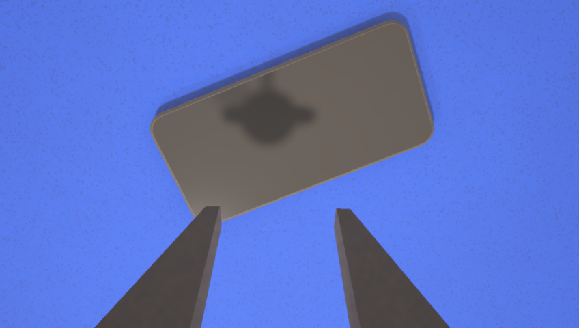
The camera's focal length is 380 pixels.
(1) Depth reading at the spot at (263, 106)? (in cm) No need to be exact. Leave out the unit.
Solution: 22
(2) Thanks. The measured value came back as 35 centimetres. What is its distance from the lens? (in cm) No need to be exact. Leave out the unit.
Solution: 35
